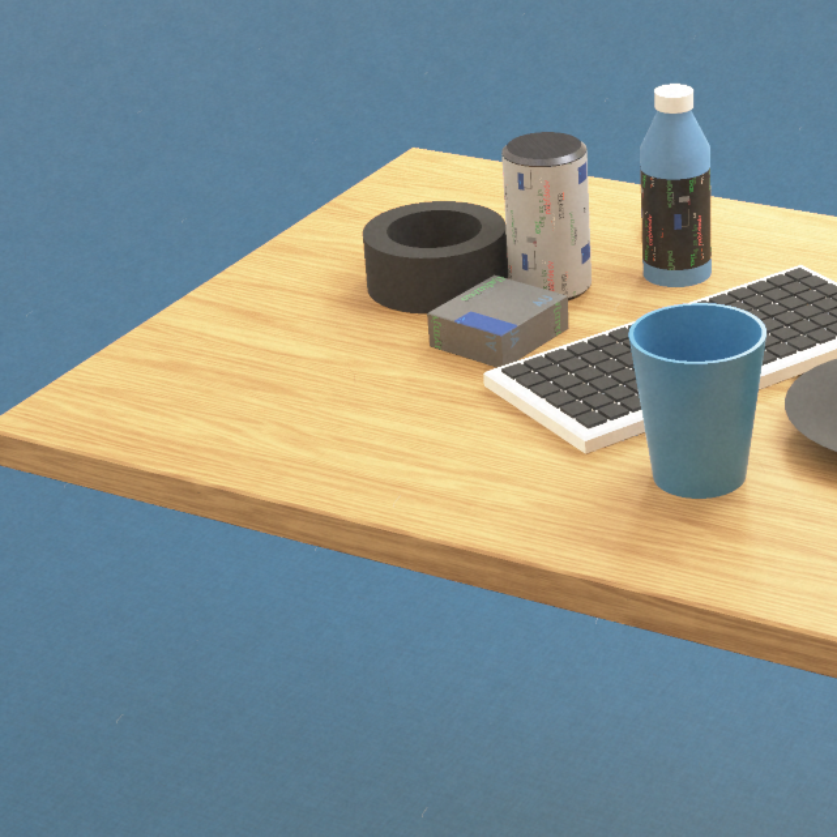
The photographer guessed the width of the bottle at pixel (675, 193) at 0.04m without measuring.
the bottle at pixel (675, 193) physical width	0.05m
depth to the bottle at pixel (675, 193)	1.74m
